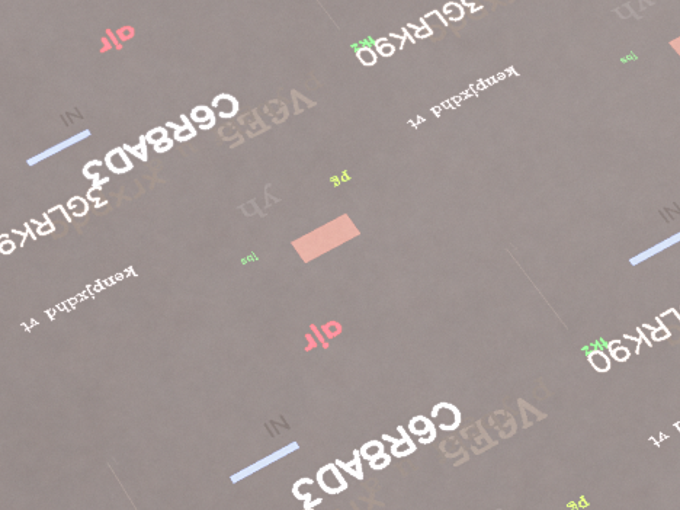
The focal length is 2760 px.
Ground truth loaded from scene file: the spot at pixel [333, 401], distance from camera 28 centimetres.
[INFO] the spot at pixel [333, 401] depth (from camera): 28 centimetres
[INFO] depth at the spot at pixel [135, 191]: 29.8 centimetres
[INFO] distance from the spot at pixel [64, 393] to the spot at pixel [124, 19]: 4.9 centimetres
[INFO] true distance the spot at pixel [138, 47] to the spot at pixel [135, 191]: 2 centimetres
